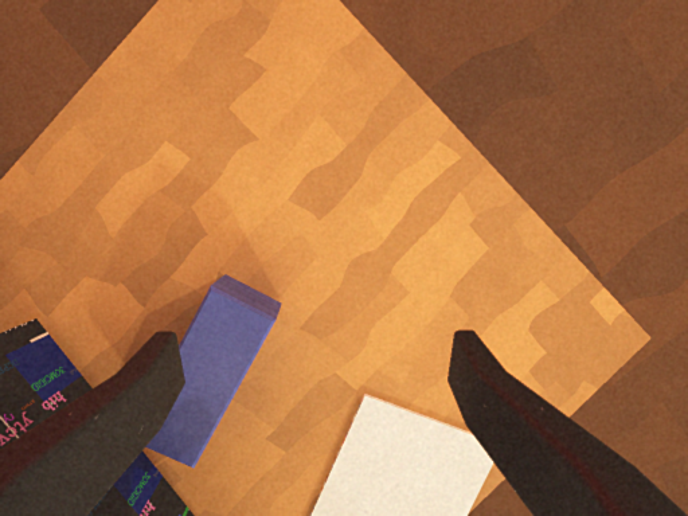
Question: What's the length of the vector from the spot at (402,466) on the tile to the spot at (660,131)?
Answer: 22.3 cm

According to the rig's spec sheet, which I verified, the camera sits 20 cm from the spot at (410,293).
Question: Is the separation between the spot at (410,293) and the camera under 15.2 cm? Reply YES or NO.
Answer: NO

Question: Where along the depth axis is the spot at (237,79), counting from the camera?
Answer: 17.9 cm

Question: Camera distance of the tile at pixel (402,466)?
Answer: 21.1 cm

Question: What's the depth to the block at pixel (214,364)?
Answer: 16.8 cm

